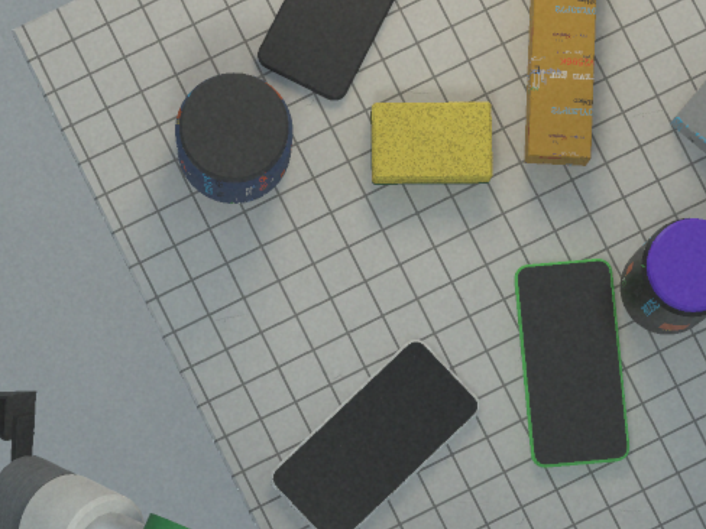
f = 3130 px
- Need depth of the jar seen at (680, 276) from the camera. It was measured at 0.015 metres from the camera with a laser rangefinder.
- 0.015 metres can't be right. It looks like about 2.16 metres.
